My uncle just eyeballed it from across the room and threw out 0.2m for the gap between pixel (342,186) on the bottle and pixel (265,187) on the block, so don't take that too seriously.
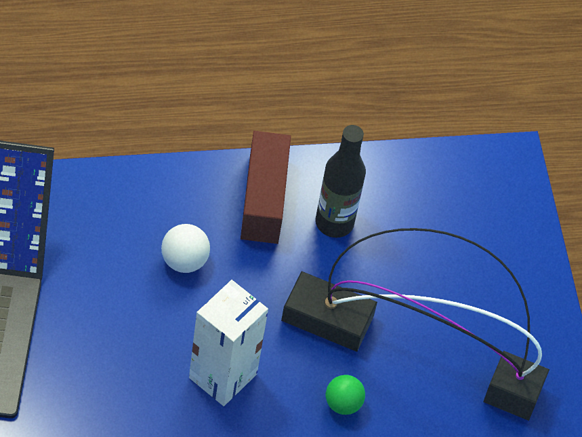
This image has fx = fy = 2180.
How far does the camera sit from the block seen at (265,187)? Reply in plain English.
3.24m or so.
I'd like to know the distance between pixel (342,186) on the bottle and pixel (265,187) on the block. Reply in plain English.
Estimated: 0.13m.
